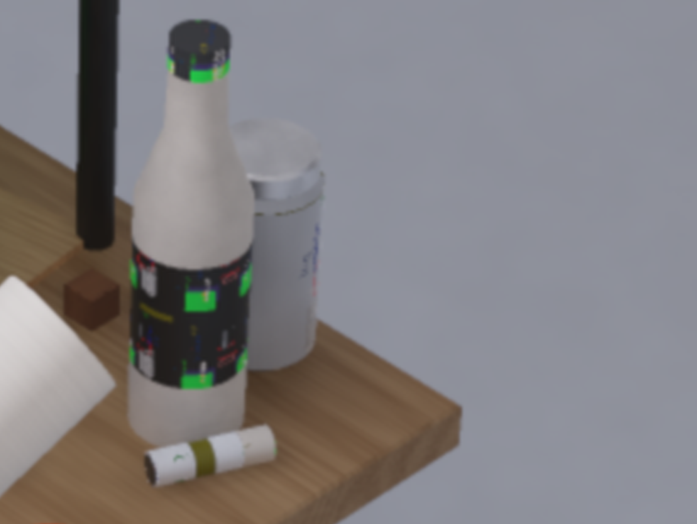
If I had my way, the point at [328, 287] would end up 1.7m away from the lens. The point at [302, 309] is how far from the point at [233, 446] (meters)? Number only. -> 0.1
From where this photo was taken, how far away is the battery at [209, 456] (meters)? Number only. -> 1.9
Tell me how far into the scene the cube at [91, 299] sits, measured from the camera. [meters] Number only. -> 2
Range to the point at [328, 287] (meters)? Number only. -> 3.5
